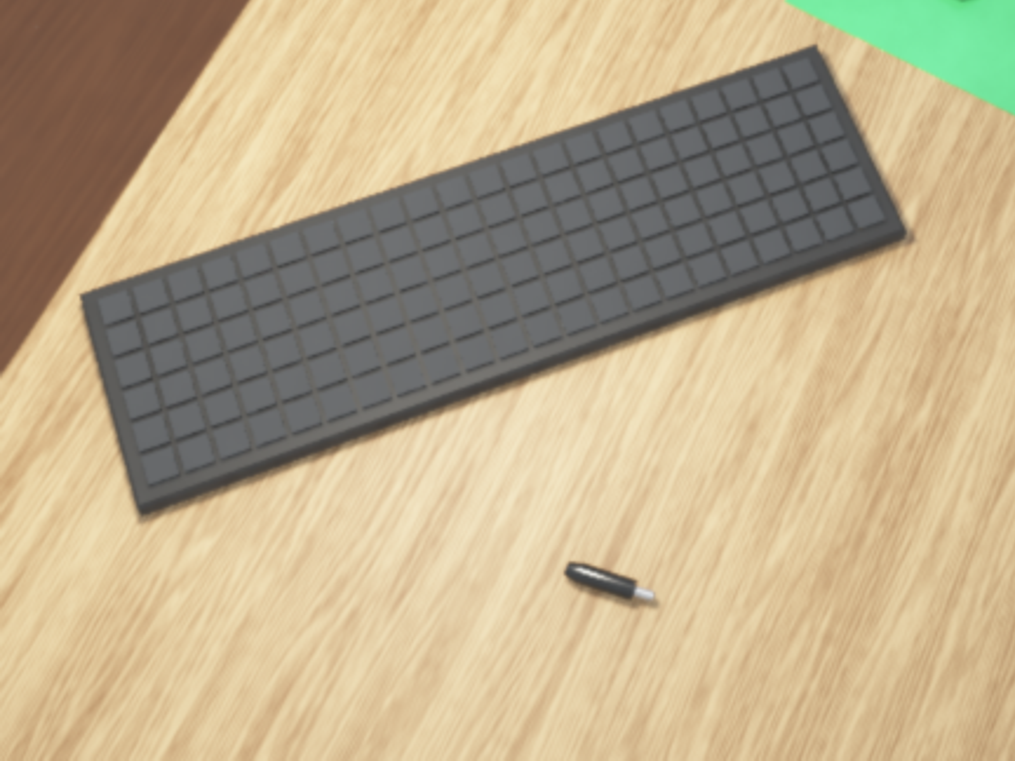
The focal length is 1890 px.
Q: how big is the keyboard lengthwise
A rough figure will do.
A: about 43 centimeters
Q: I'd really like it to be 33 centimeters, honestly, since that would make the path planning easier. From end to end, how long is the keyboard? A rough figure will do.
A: about 43 centimeters
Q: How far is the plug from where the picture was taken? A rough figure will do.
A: about 96 centimeters
